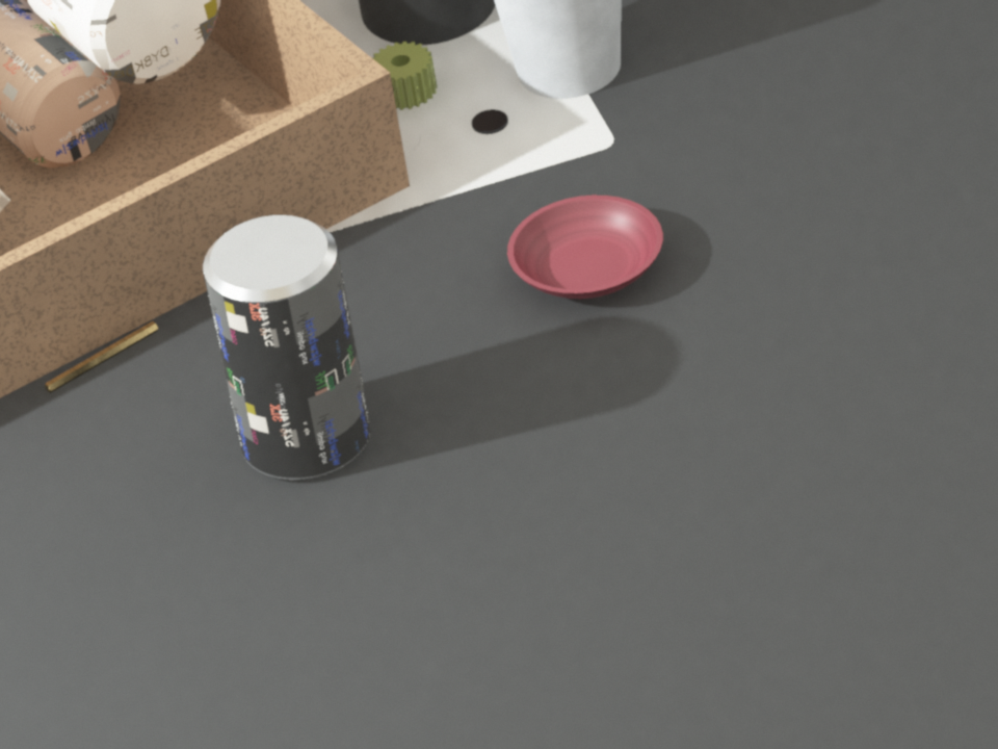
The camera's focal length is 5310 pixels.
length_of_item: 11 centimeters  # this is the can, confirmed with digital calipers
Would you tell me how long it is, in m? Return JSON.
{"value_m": 0.11}

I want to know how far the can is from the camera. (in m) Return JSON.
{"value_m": 2.13}

